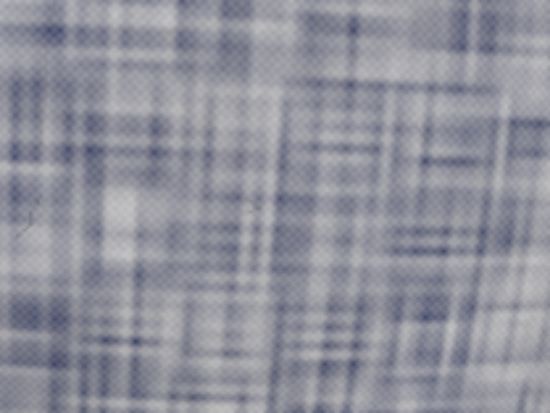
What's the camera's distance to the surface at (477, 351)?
10.5 cm
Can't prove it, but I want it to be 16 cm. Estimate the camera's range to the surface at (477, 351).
10.5 cm
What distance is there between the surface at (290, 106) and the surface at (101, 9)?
2.4 cm
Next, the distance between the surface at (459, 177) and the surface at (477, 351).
2.3 cm
